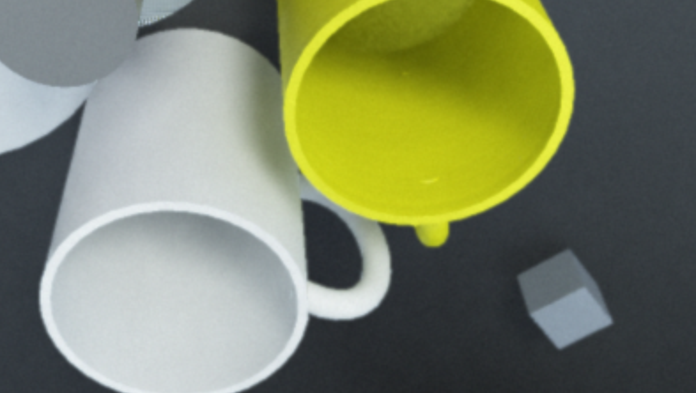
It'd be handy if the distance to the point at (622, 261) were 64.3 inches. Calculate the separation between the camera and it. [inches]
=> 19 inches.
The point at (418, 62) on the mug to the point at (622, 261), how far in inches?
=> 6.1 inches.
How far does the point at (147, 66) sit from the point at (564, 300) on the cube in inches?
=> 8.2 inches.
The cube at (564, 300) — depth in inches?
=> 18 inches.
